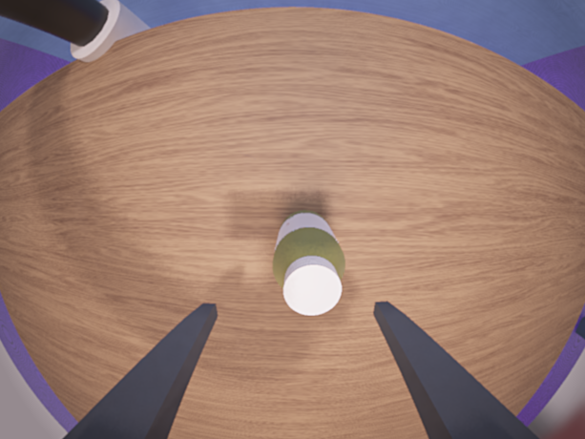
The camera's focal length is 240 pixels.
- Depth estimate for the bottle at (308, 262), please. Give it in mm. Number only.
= 121
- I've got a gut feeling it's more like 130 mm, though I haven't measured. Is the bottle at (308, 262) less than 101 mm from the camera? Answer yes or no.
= no
